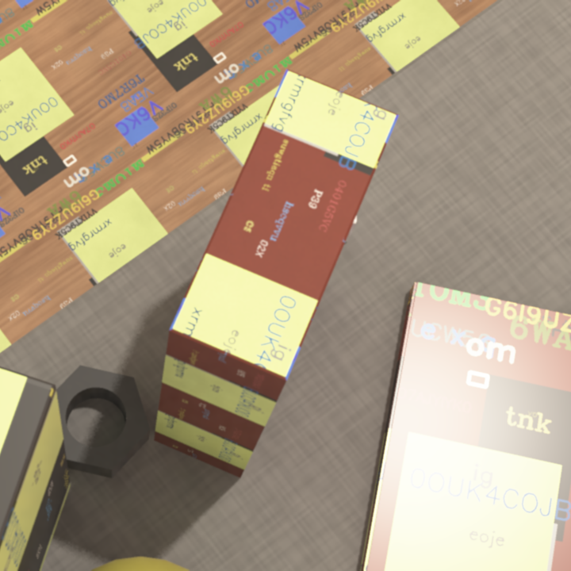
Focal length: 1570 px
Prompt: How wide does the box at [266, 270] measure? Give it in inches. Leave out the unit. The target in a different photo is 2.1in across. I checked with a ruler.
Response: 1.5

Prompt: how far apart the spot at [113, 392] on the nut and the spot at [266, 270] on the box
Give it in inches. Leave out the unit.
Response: 6.4

